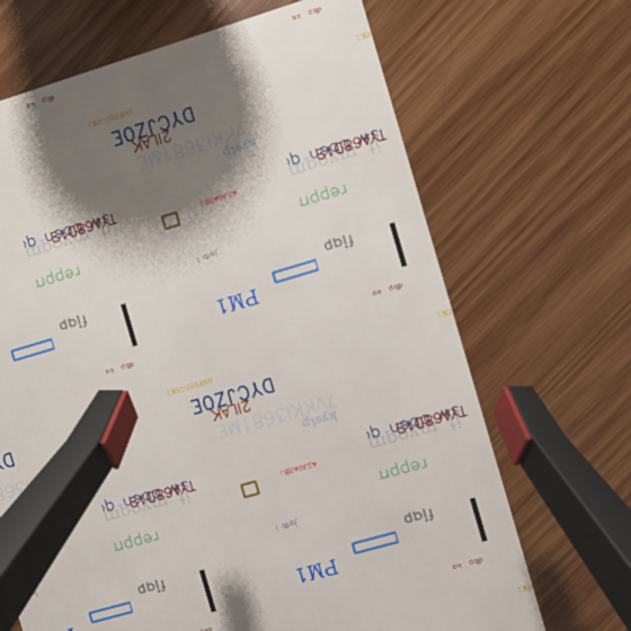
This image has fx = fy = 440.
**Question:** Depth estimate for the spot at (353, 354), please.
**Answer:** 18 cm.

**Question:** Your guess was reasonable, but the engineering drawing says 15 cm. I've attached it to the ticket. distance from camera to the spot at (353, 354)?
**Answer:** Using the given value, 15 cm.

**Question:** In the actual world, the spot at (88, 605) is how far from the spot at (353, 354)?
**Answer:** I get 12.8 cm.

